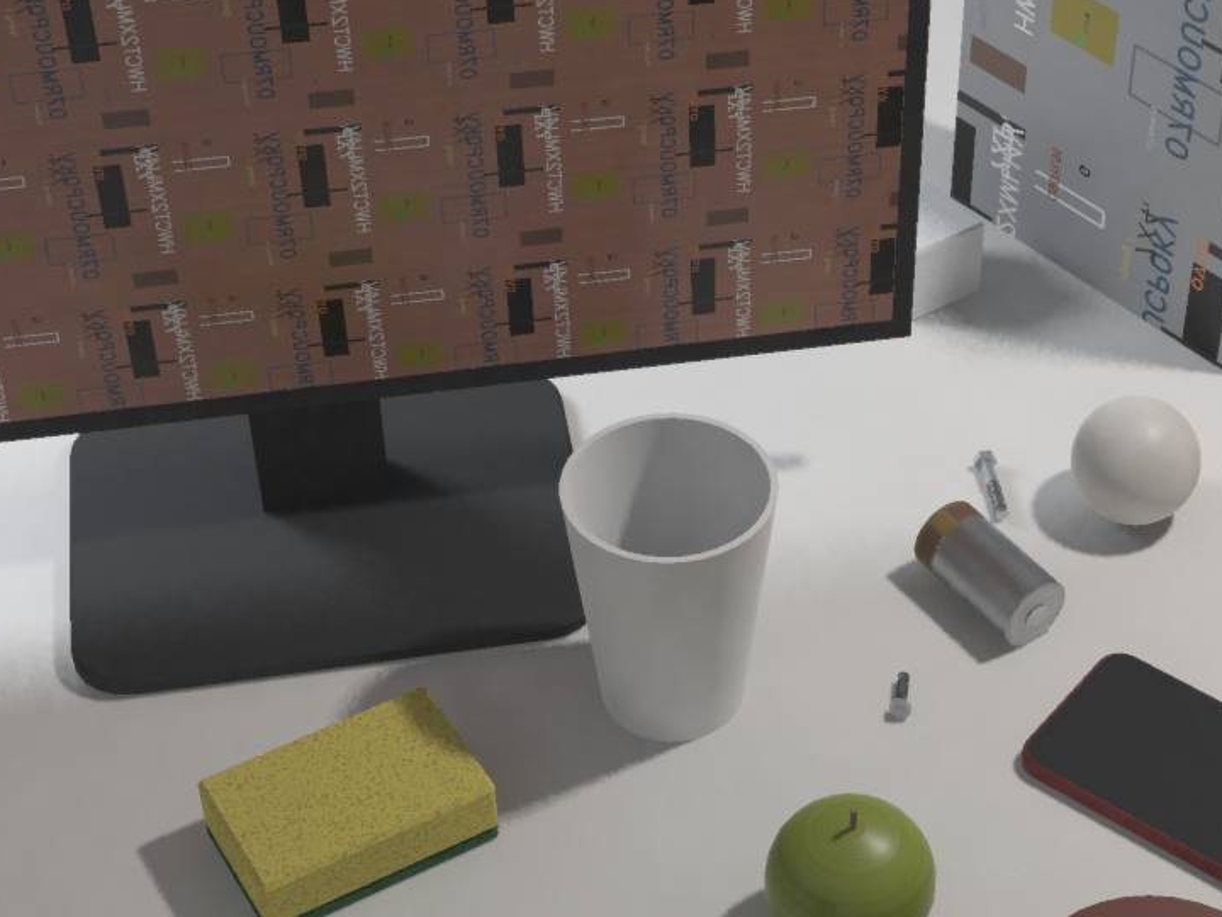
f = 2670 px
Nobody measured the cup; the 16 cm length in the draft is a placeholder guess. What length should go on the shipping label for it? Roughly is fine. 13 cm
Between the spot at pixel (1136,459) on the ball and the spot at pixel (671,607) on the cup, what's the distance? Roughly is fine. 24 cm
